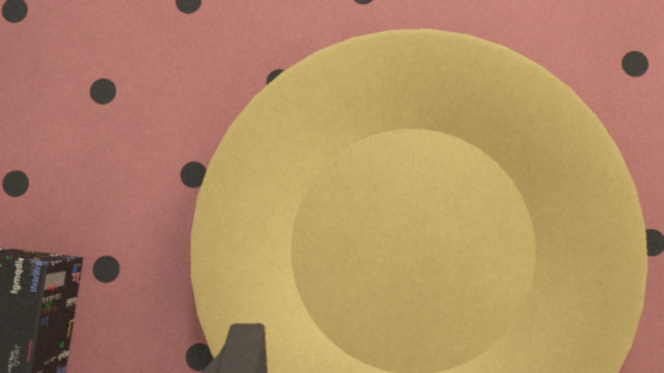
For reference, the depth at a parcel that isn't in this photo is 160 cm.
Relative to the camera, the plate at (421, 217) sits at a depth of 23.4 cm.
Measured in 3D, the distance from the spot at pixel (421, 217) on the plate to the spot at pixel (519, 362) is 7.6 cm.
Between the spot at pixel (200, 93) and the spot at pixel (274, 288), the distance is 9.8 cm.
